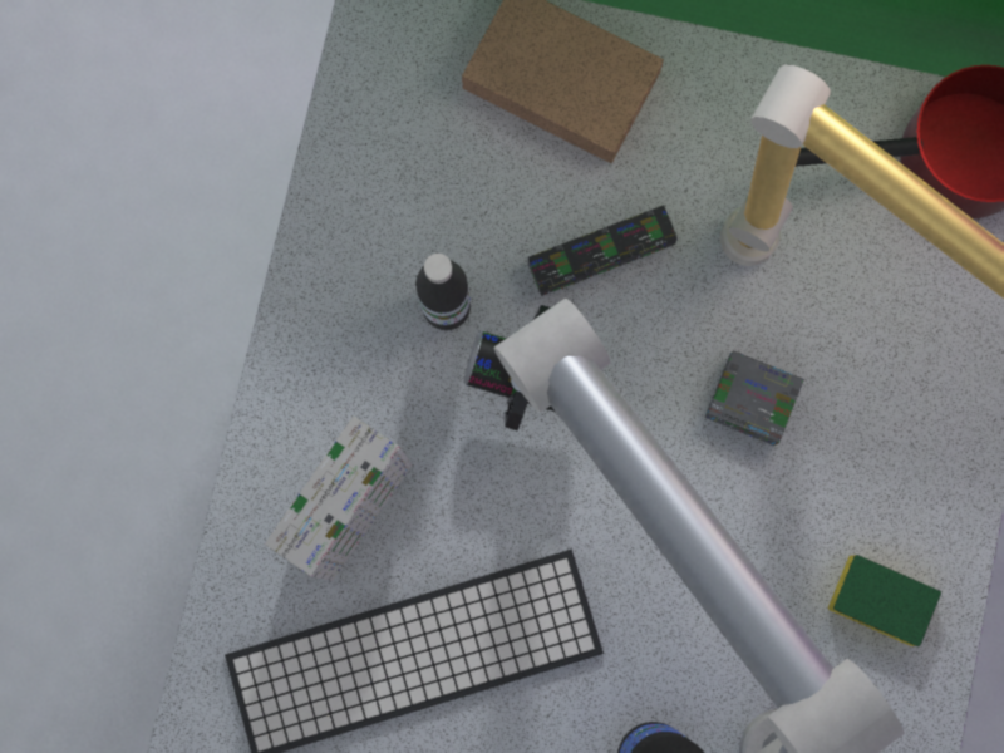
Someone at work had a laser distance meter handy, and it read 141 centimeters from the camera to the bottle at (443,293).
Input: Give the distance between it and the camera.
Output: 141 centimeters
